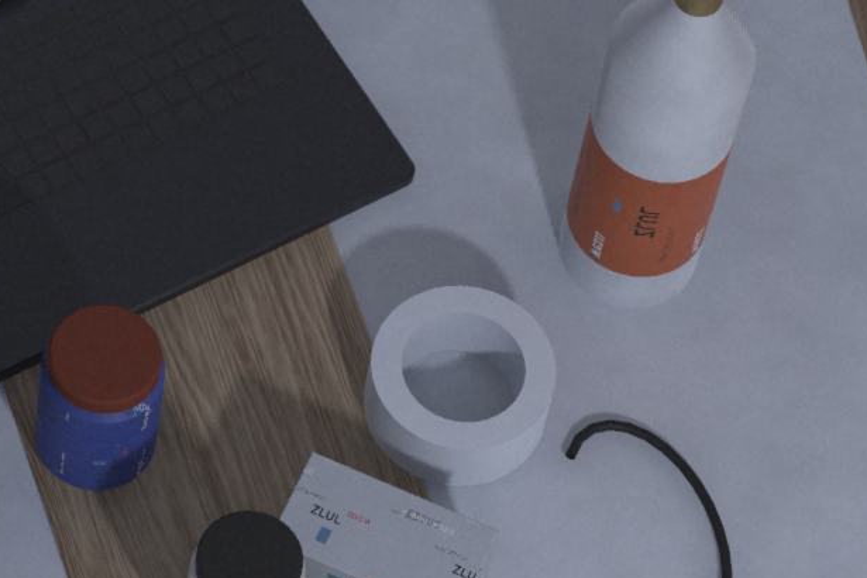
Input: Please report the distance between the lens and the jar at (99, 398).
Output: about 3.26 m
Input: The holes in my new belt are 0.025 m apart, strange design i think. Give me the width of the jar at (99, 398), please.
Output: about 0.07 m
